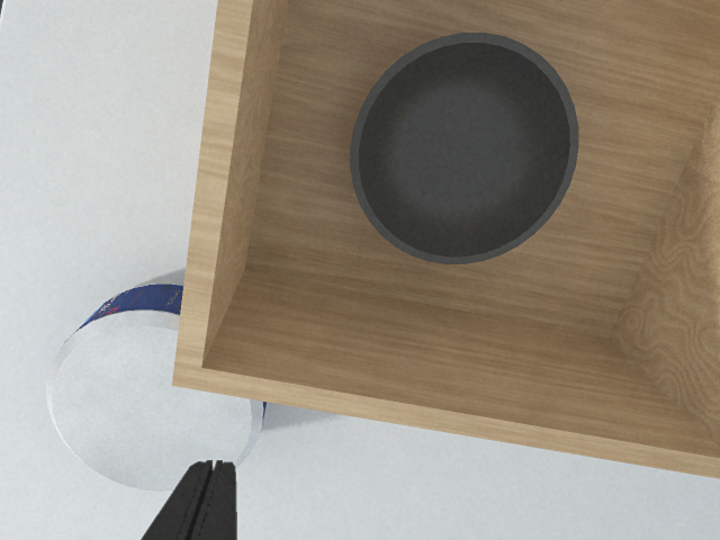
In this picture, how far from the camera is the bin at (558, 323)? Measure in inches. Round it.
9 in
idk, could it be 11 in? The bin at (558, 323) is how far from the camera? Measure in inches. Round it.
9 in
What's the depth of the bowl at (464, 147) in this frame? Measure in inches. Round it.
8 in
